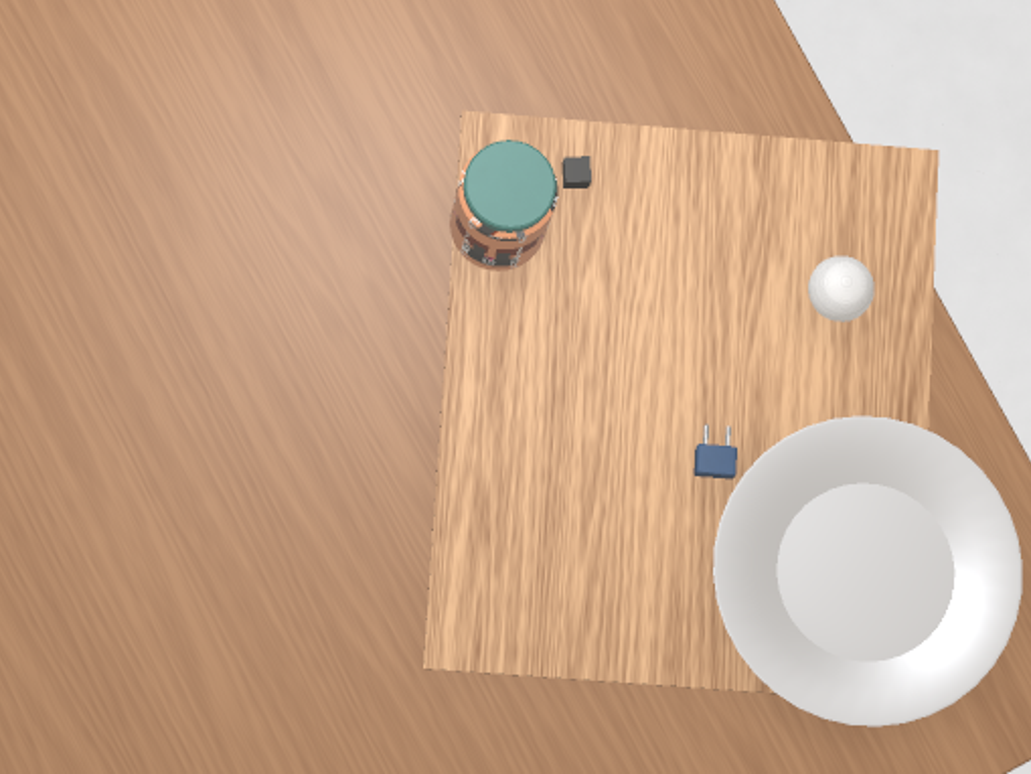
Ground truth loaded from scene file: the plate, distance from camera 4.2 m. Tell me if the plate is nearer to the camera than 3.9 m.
Nope.

